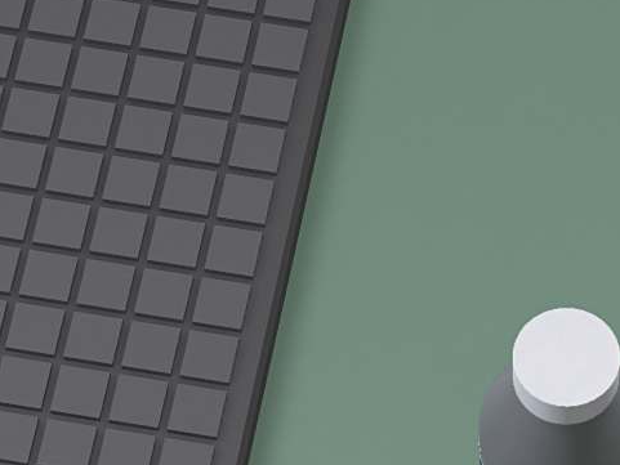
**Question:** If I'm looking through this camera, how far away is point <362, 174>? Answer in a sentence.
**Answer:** The depth of point <362, 174> is 1.27 m.

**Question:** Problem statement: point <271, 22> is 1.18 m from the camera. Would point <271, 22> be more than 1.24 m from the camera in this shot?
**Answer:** No

